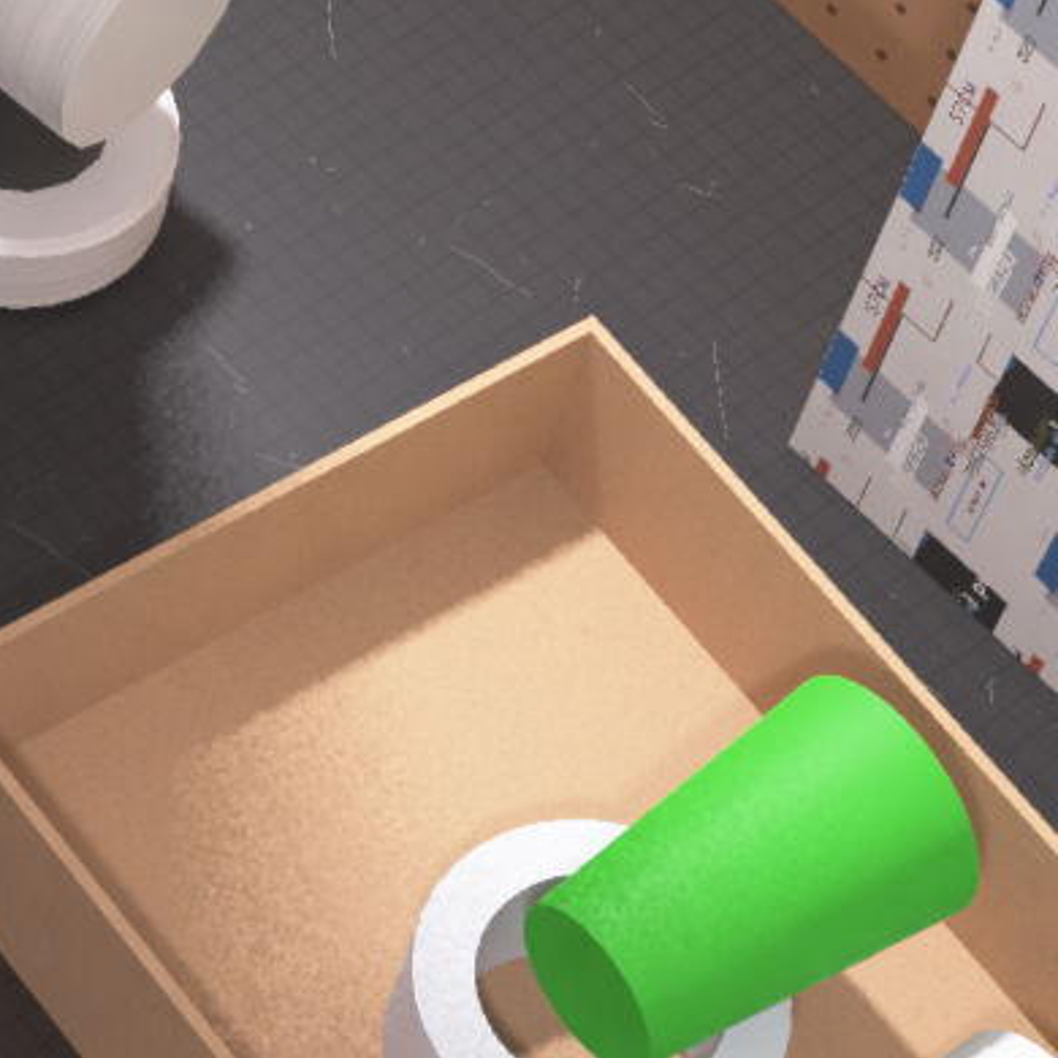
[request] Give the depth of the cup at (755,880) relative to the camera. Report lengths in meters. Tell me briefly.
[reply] I'd say 1.44 m.
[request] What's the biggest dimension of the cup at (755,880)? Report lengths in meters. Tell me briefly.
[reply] Somewhere around 0.13 m.
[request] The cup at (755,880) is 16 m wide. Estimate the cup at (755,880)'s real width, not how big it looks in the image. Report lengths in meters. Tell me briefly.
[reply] About 0.07 m, going by the photo. Is 16 m a typo?
